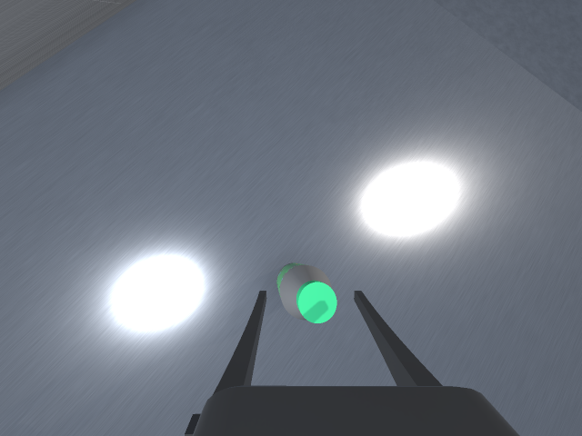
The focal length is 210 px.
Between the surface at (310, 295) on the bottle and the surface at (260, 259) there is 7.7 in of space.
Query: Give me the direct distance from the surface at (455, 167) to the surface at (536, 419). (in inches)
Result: 18.3 in
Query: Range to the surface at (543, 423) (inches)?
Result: 14.2 in
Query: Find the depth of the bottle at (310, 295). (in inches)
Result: 7.2 in
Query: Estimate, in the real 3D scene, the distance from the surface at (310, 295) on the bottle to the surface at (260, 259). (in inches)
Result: 7.7 in
